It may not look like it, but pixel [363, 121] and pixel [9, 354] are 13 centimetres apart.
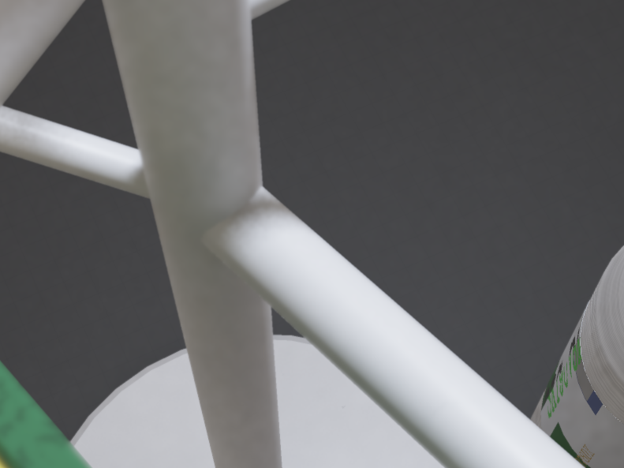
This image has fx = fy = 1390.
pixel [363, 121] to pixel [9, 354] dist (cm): 13
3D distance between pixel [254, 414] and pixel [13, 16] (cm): 14.8
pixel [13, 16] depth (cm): 10.2
